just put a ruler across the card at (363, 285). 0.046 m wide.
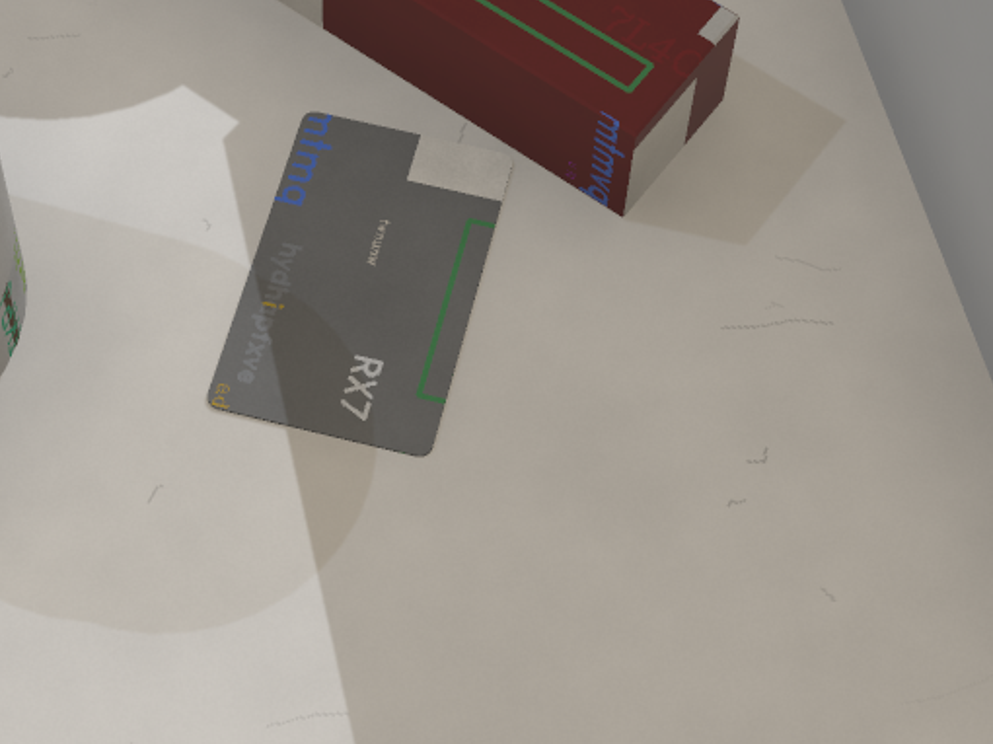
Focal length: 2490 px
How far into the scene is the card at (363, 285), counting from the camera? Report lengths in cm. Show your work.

Physical size = 4.6 cm (your figure)
Edges: (257, 252), (469, 312)
Apparent size = √((469 − 257)² + (312 − 252)²) = 220 px
Depth = focal length × physical size ÷ apparent size = 2490 × 4.6 ÷ 220 = 52.1 cm
